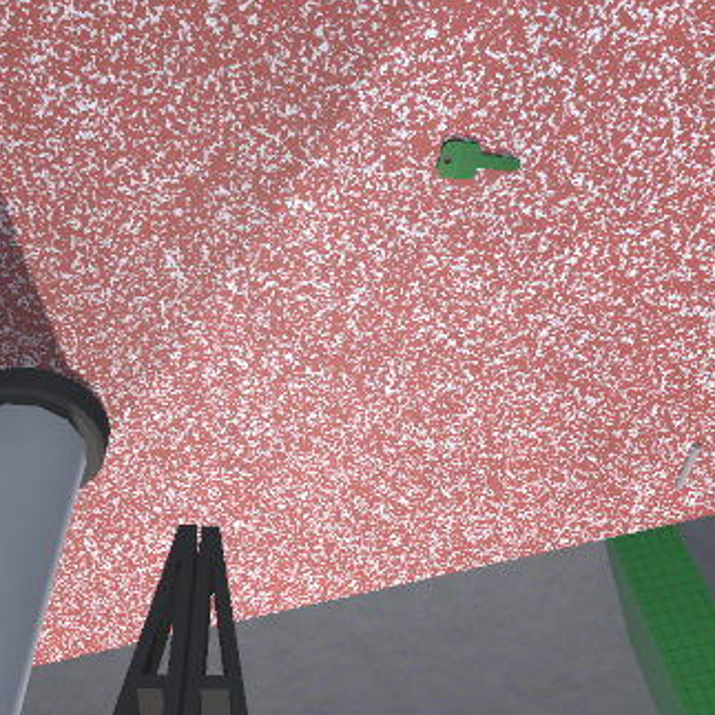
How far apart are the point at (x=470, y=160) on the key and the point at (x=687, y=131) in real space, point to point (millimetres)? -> 100 mm
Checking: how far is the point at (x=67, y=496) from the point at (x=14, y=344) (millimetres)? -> 90 mm
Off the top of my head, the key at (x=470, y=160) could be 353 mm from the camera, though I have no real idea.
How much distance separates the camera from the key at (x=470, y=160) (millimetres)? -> 370 mm
